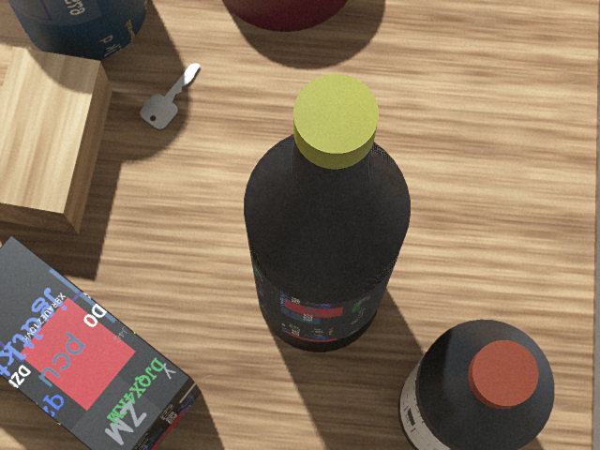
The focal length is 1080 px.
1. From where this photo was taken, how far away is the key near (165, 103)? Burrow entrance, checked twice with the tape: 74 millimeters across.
That's 699 millimeters.
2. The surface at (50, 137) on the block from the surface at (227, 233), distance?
approx 123 millimeters
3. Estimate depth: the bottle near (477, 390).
490 millimeters from the camera.
